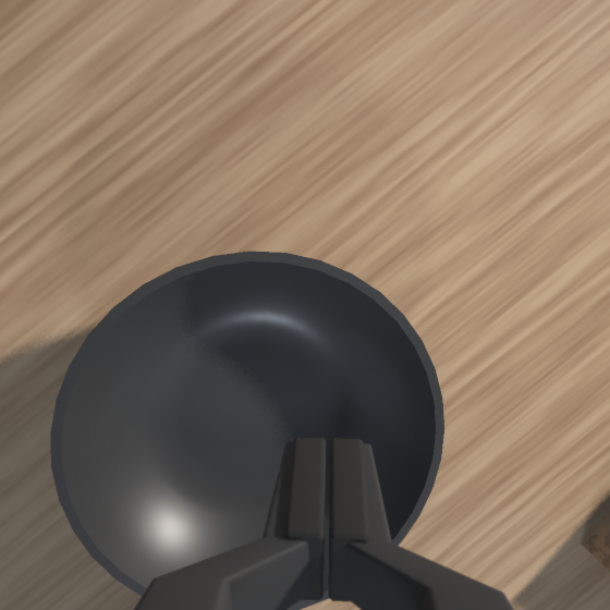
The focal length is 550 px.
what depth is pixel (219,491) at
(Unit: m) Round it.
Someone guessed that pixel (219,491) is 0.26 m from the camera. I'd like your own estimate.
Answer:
0.2 m.
